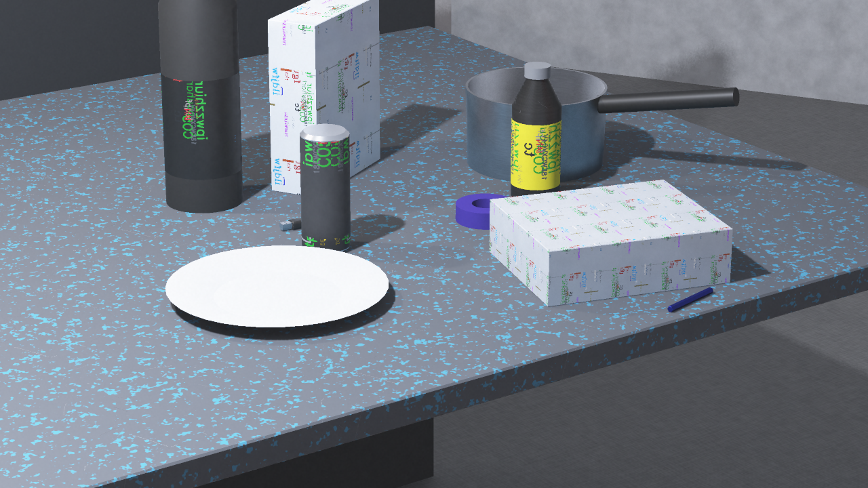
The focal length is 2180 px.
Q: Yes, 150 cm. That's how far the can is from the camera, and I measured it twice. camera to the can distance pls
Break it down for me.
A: Distance from the camera = 150.0 cm (from the question)
There's nothing to calculate: the depth is 150.0 cm.
